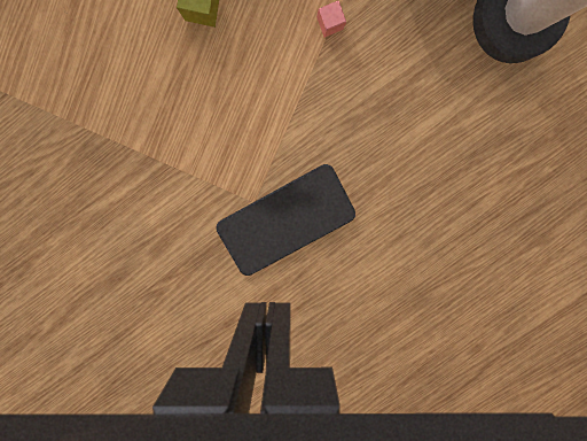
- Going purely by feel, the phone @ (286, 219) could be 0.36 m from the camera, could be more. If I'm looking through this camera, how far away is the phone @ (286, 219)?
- Its depth is about 0.38 m.
